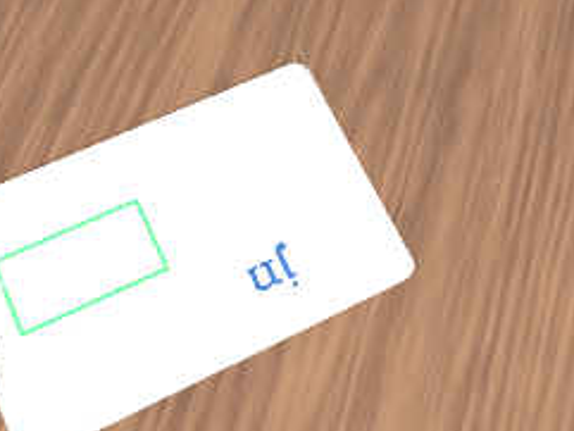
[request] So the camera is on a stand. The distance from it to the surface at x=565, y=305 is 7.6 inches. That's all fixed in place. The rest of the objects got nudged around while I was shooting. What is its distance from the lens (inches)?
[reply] 7.6
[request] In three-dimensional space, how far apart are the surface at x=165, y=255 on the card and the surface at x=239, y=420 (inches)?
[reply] 1.4
